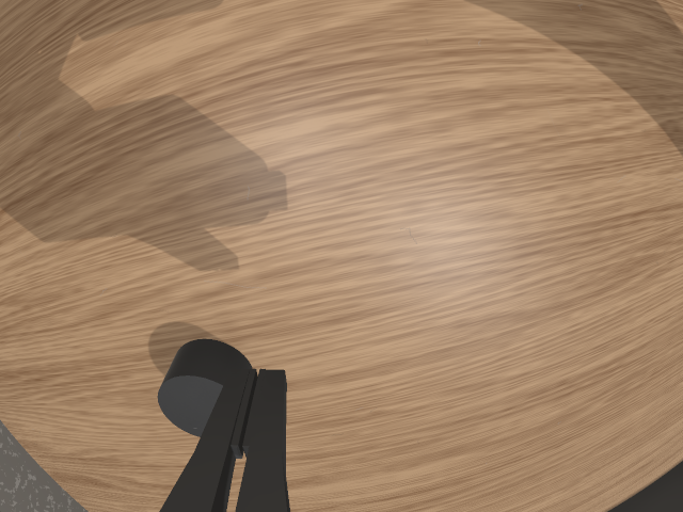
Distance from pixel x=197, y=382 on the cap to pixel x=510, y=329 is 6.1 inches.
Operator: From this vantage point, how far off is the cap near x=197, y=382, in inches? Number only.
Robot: 5.3
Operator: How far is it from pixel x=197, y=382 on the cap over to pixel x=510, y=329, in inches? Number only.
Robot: 6.1
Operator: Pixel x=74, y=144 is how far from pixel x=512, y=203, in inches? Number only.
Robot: 7.7
